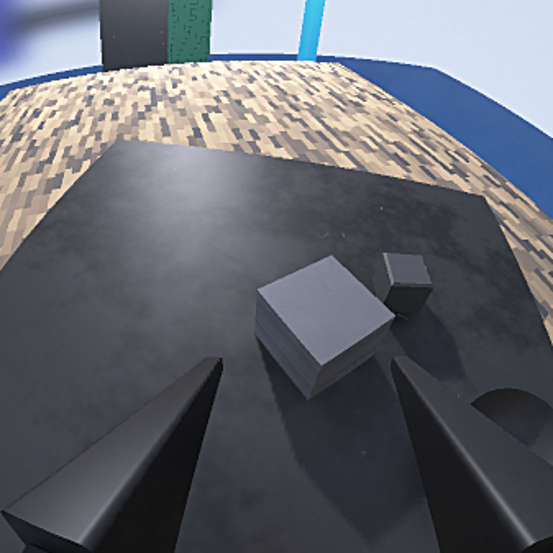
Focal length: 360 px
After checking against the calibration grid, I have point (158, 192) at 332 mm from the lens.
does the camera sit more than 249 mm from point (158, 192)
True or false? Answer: True.
